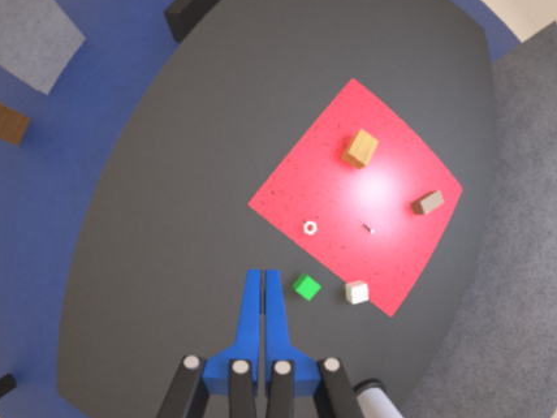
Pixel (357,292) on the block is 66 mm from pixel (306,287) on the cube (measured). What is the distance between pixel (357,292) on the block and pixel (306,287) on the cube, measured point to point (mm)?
66
